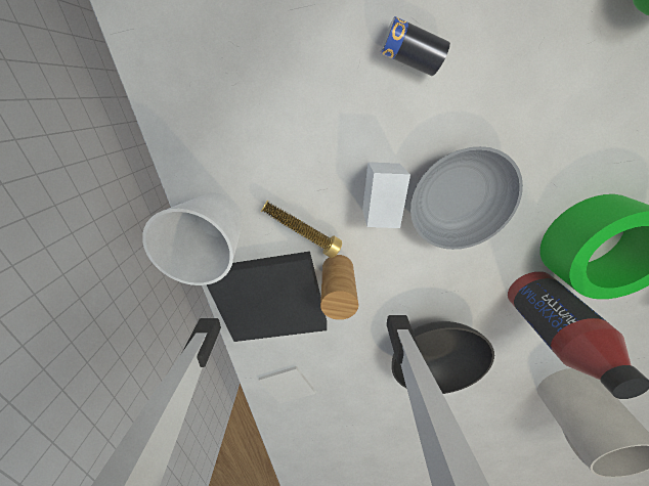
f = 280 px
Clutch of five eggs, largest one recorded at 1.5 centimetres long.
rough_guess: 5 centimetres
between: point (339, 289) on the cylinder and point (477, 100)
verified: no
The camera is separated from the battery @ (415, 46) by 22 centimetres.
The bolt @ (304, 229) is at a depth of 31 centimetres.
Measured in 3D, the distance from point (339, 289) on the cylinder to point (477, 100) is 22.5 centimetres.
